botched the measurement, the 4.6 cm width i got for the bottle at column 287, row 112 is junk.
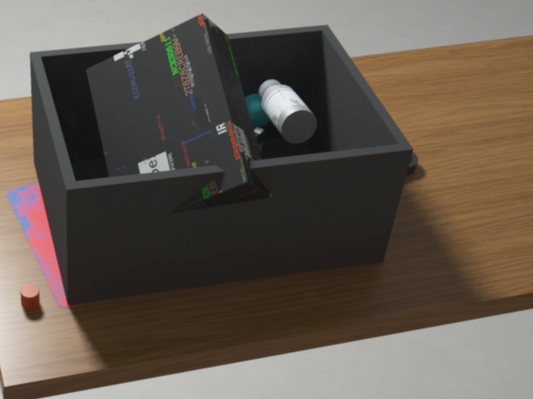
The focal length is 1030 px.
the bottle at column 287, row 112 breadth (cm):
4.3
